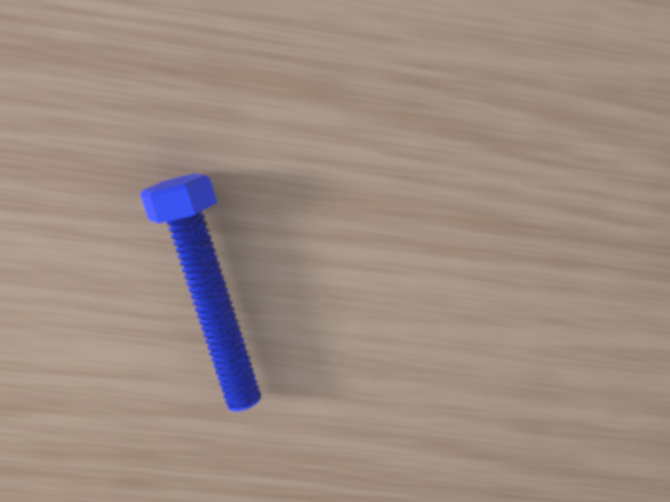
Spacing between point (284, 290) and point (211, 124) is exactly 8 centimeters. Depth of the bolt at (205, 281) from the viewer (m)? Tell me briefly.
Depth: 0.291 meters.

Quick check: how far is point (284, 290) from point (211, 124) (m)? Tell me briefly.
Straight line: 0.08 meters.

